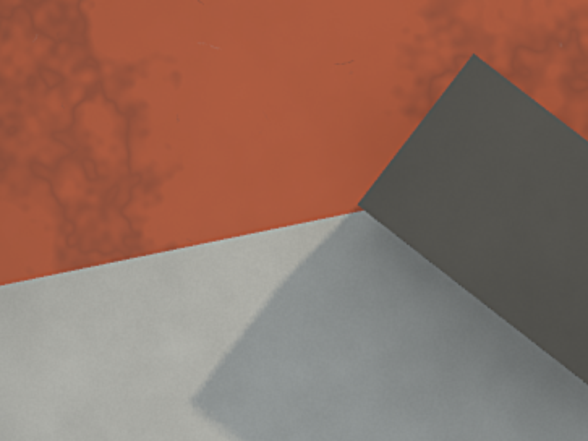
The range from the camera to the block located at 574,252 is 0.188 m.
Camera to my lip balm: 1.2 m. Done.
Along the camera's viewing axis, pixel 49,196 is 0.276 m out.
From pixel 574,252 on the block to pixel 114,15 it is 0.185 m.
